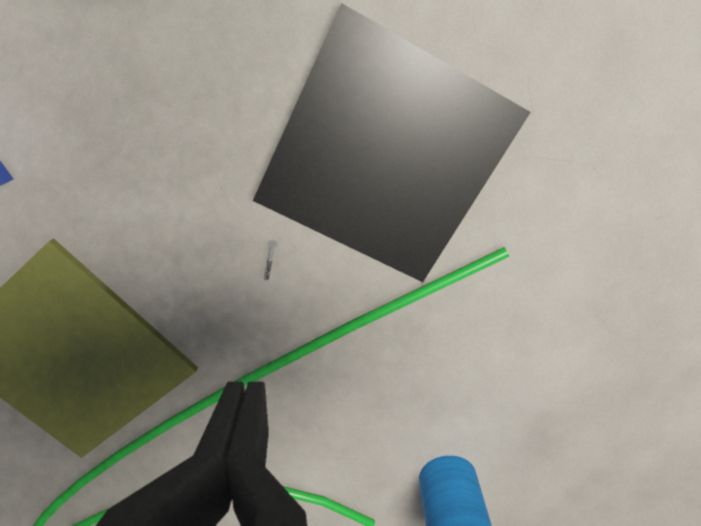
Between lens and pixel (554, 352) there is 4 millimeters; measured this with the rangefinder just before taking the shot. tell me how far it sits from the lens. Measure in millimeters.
4 millimeters can't be right. It looks like about 278 millimeters.
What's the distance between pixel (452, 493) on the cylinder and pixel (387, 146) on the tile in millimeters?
Approx. 198 millimeters
